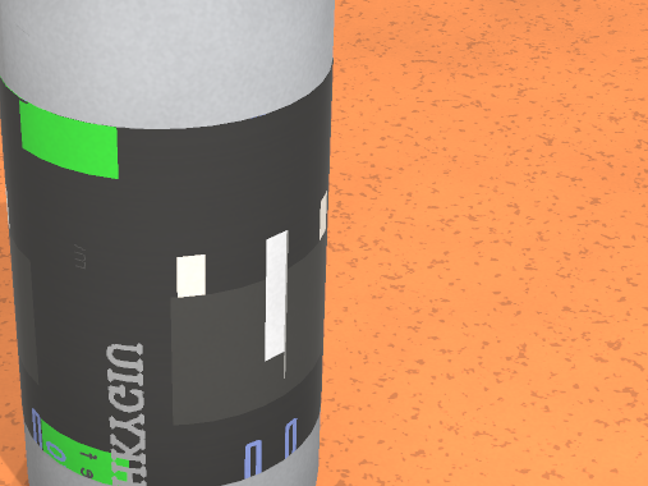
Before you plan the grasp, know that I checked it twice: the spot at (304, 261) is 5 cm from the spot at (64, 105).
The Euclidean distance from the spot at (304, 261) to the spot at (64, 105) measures 5 cm.
